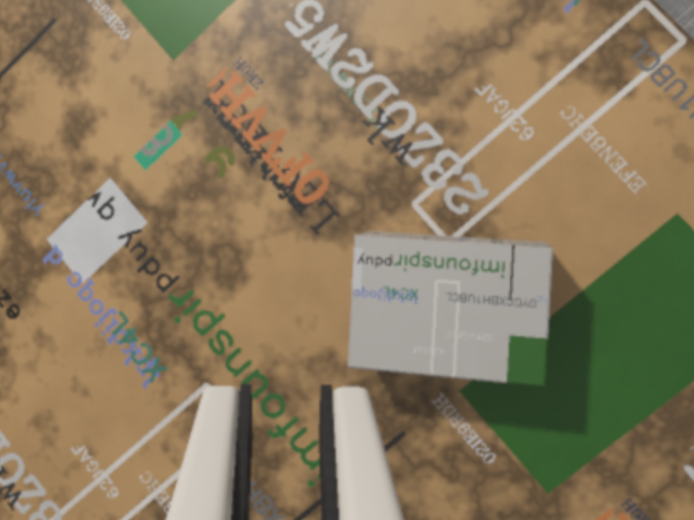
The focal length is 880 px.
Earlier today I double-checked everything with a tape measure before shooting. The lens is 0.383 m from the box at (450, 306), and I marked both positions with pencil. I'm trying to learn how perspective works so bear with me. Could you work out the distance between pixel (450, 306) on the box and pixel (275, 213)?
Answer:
~0.111 m.
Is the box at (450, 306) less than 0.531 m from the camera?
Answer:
Yes.
